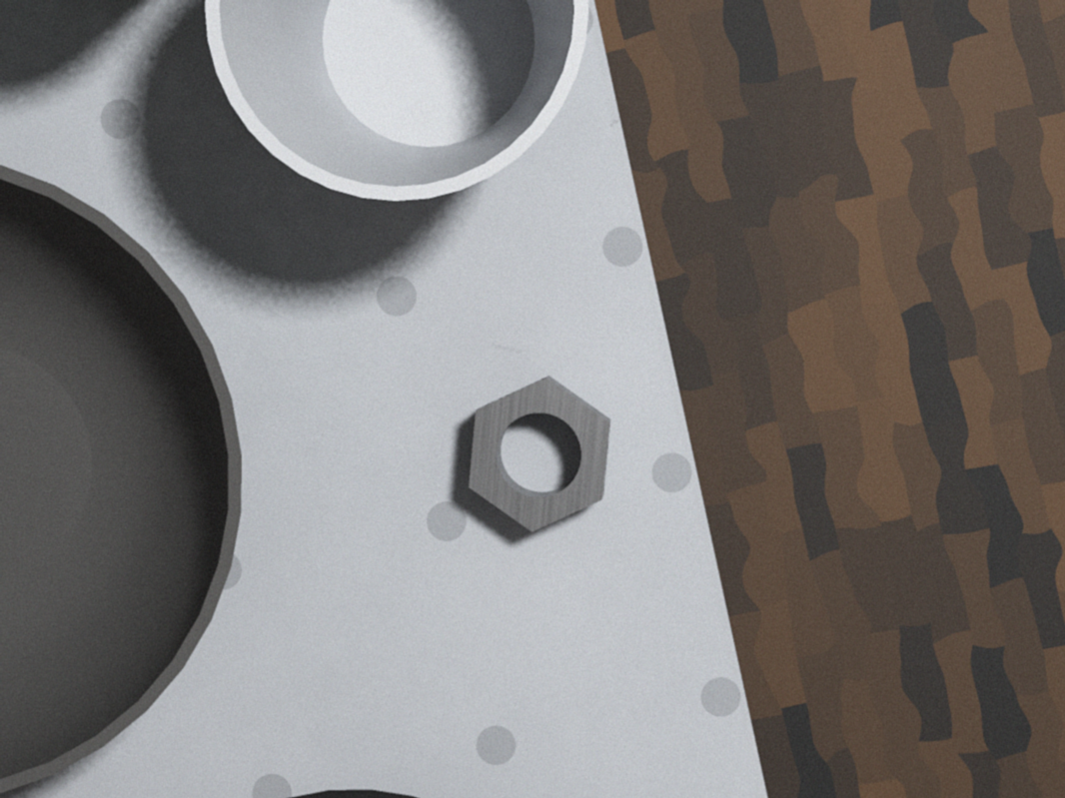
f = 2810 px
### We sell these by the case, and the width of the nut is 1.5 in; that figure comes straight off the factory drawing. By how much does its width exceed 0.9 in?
That would be 0.6 in.

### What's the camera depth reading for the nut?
The camera is separated from the nut by 27.2 in.

